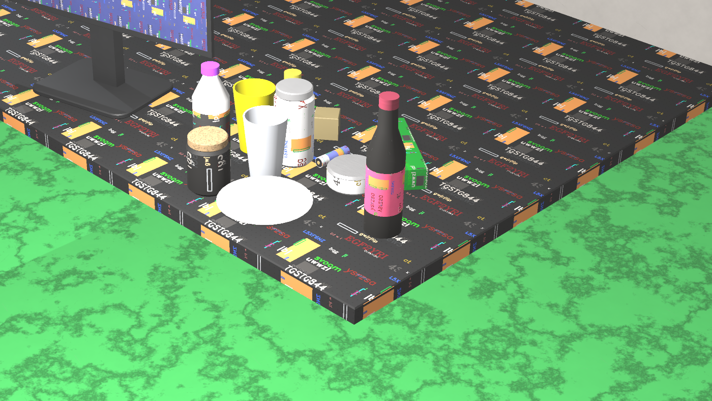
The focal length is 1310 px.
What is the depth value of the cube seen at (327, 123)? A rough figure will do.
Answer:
approximately 2.3 m
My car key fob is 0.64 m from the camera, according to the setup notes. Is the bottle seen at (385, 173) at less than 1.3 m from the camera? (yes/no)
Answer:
no
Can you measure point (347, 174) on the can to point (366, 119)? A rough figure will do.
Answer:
approximately 0.3 m
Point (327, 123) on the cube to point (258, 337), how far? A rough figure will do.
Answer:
approximately 0.8 m
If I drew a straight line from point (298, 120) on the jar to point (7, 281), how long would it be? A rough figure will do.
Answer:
approximately 1.2 m
